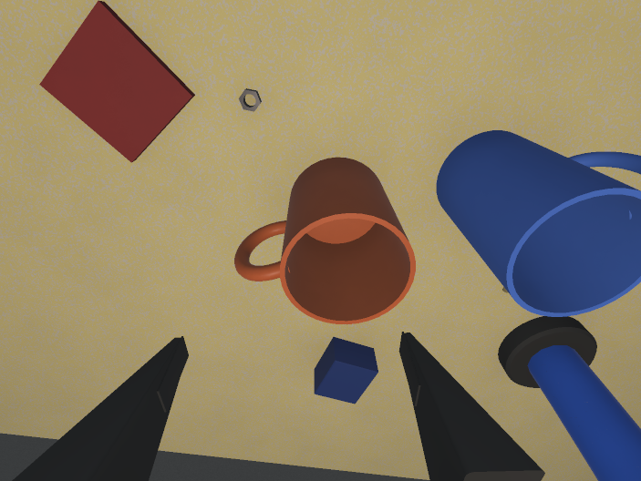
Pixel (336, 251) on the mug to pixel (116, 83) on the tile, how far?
7.6 inches.
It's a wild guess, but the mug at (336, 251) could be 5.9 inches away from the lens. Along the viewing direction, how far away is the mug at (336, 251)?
11 inches.
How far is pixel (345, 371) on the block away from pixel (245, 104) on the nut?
10 inches.
